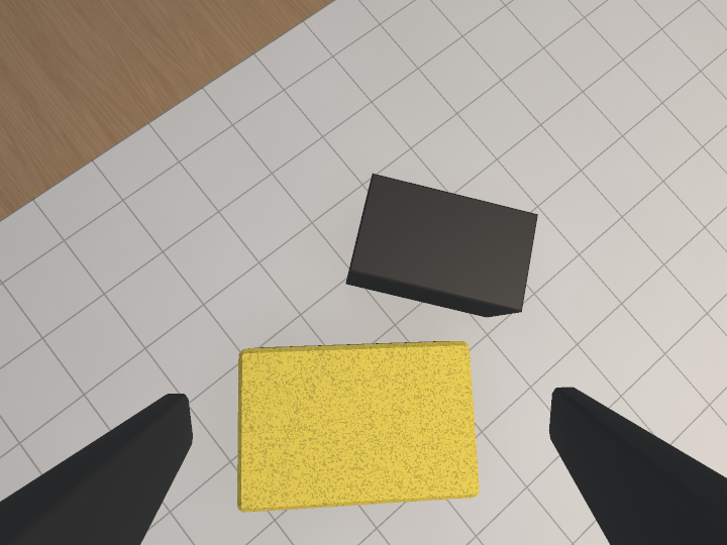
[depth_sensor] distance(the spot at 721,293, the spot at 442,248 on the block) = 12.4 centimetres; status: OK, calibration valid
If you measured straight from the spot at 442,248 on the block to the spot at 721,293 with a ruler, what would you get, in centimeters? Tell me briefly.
According to the information above, 12.4 cm.

